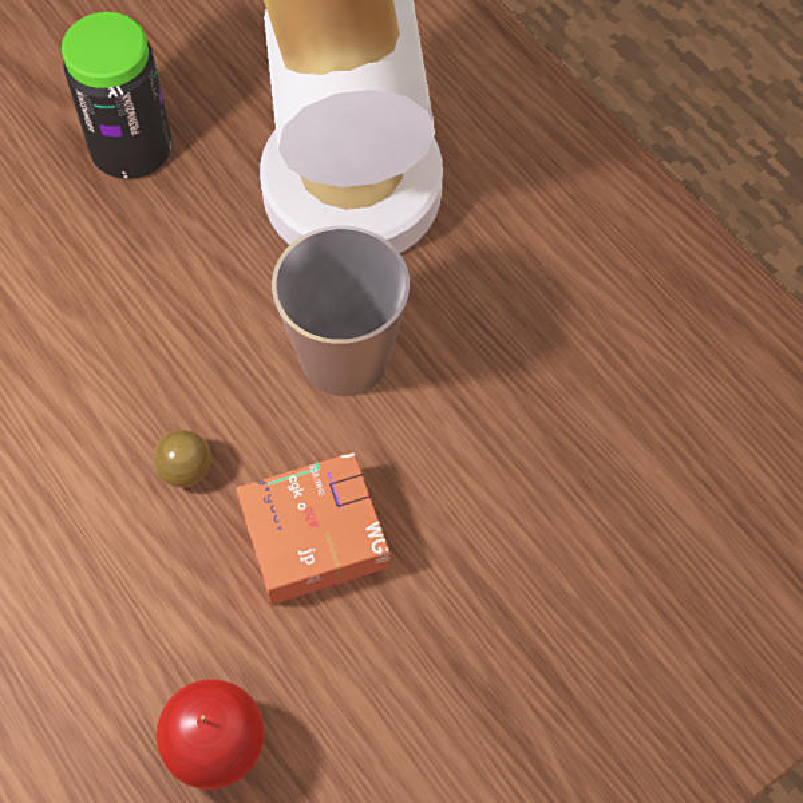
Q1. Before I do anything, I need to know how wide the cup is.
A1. Width-wise, the cup comes in at 9 cm.

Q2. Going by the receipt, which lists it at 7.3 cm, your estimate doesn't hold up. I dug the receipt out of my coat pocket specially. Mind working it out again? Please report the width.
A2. The span of the cup from edge to edge is 7.3 cm.

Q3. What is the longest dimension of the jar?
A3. The overall length of the jar works out to 10.6 cm.

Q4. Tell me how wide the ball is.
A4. The width of the ball is 3.1 cm.

